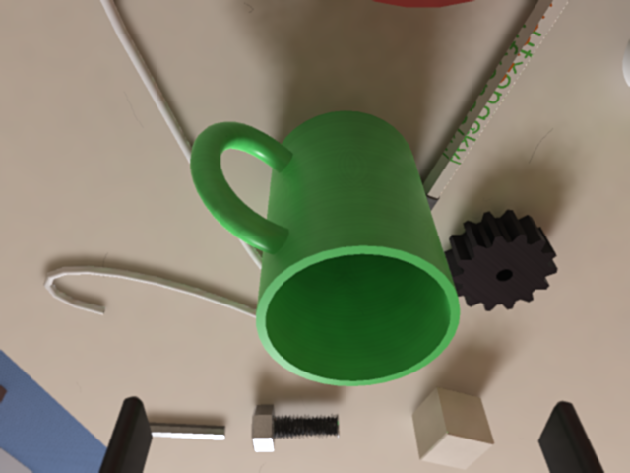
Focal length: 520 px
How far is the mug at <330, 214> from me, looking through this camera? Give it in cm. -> 16.3 cm
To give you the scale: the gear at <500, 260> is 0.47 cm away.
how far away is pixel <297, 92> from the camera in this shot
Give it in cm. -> 21.4 cm
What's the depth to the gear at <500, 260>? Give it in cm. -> About 24.6 cm, going by the photo. Is 0.47 cm a typo?
